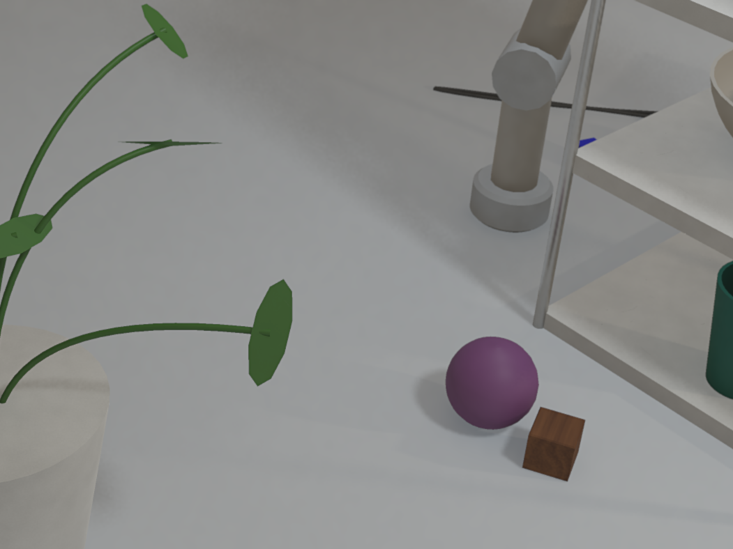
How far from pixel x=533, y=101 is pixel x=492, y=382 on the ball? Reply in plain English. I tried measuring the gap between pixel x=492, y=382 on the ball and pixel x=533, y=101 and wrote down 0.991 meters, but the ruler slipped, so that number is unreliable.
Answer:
About 0.291 meters.
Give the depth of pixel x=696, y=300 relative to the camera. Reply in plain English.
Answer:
I'd say 1.091 meters.
